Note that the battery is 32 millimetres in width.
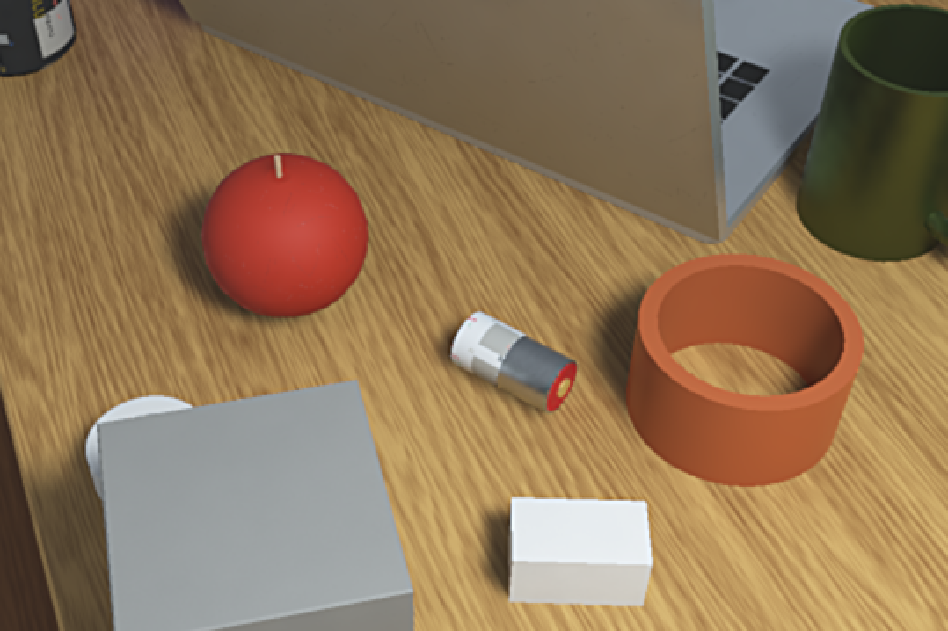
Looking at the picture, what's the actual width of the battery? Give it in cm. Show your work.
Physical size = 3.2 cm (as stated)
So the width is 3.2 cm.
